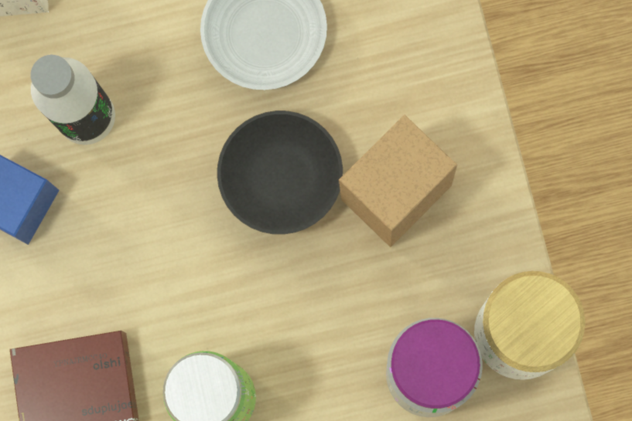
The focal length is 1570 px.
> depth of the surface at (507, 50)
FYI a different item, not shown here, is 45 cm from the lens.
Around 208.6 cm
